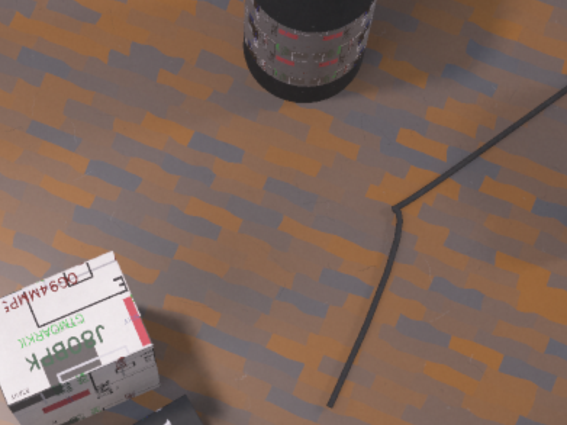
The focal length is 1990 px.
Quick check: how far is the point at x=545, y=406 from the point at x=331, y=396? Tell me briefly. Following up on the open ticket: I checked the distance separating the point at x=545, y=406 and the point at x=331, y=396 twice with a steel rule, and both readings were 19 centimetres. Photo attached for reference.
Straight line: 19 centimetres.
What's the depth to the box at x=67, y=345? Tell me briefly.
That's 155 centimetres.
